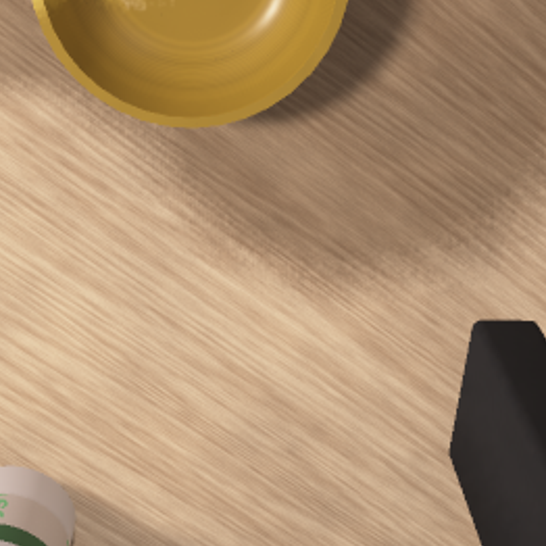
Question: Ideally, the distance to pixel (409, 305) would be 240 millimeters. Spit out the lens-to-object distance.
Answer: 319 millimeters

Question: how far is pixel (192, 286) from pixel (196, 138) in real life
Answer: 51 millimeters

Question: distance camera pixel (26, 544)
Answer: 318 millimeters

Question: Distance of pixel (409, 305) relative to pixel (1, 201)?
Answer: 135 millimeters

